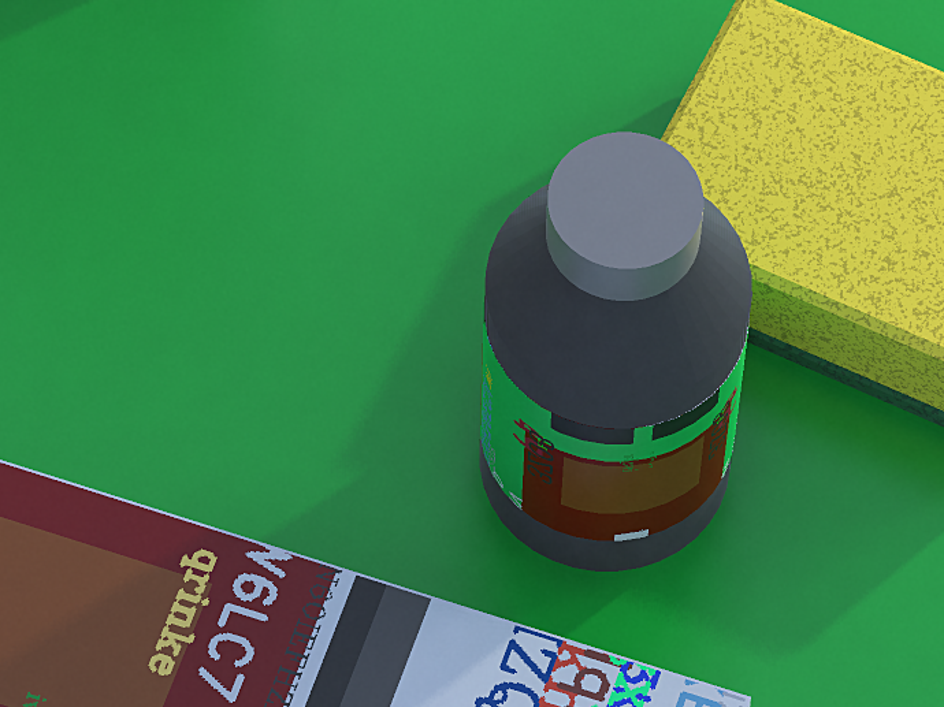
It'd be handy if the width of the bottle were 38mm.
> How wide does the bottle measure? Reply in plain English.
51mm or so.
